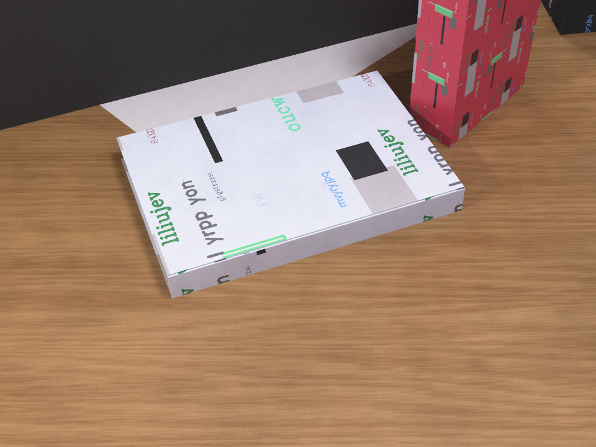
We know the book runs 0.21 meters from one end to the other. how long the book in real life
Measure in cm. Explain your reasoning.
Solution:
Real size ≈ 21.0 cm (given)
So the length is 21.0 cm.
